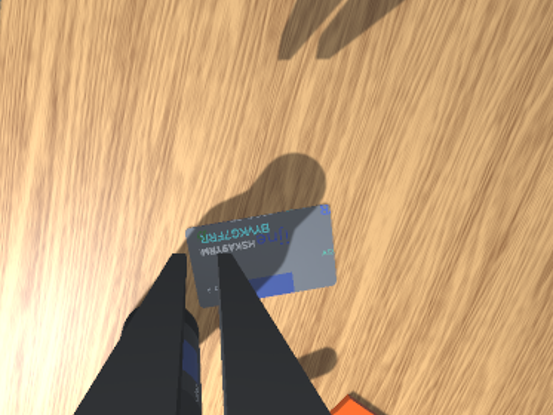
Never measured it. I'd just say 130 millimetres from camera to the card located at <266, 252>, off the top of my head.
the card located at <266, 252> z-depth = 250 millimetres
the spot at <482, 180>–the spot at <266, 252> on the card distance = 133 millimetres
